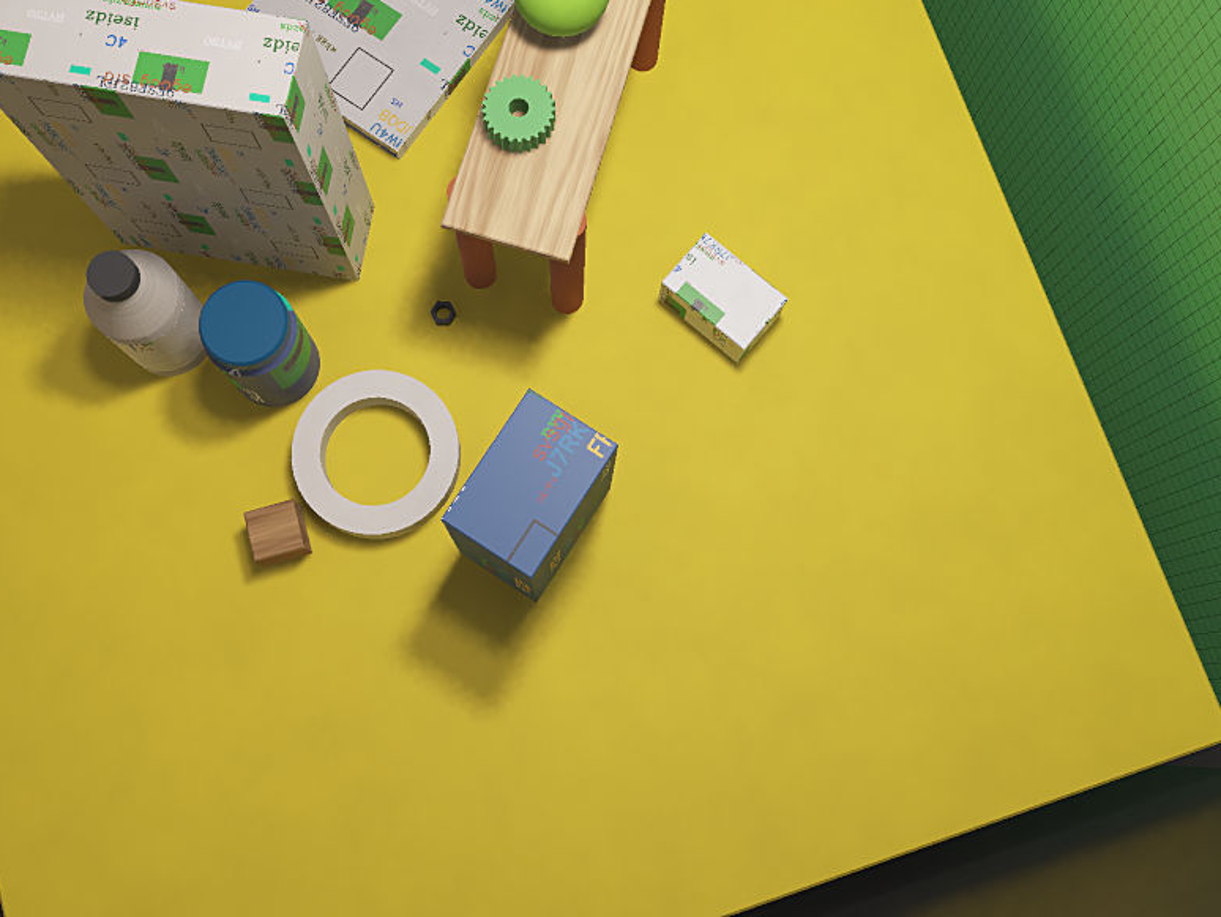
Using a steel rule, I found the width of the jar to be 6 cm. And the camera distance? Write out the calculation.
Real span ≈ 6.0 cm (as stated)
Edges: (226, 376), (292, 310)
Span in pixels = sqrt((292 - 226)^2 + (376 - 310)^2) = 93 px
Focal length ≈ 1440 px
Depth = focal length * real span / span in pixels = 1440 * 6.0 / 93 = 92.9 cm
